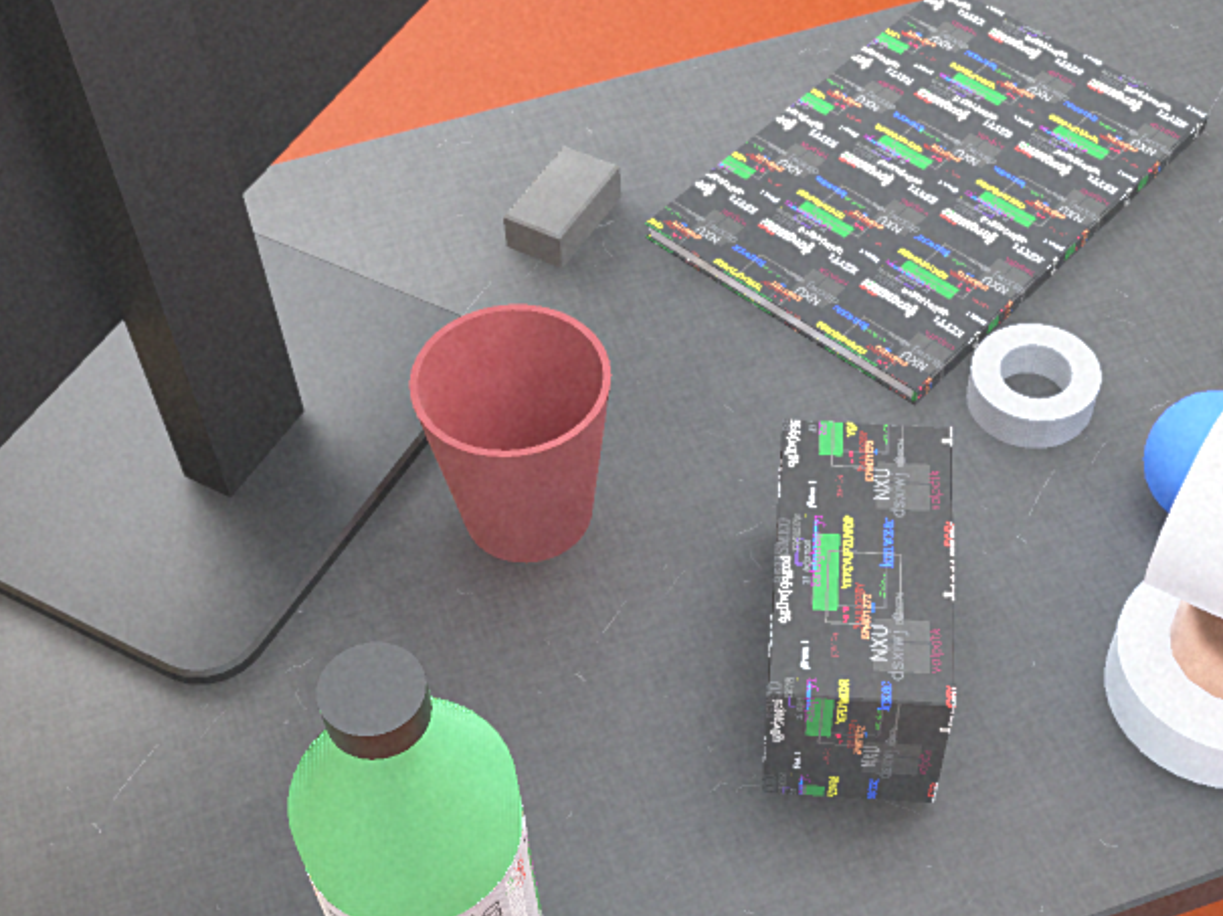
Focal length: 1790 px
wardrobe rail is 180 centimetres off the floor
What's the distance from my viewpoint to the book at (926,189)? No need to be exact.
The camera is 86 centimetres from the book at (926,189).
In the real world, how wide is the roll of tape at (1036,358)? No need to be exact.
Around 5 centimetres, I'd say.
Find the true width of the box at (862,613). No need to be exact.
6 centimetres wide.
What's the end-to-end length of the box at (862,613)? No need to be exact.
Looks like 14 centimetres.
